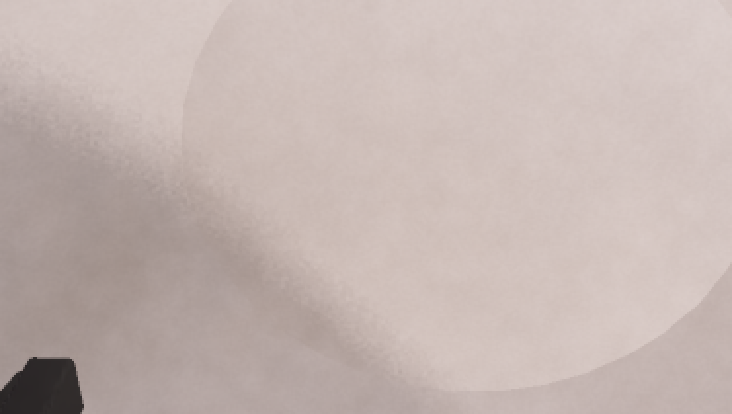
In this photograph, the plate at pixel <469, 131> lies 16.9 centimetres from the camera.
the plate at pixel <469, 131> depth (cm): 16.9
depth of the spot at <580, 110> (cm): 16.6
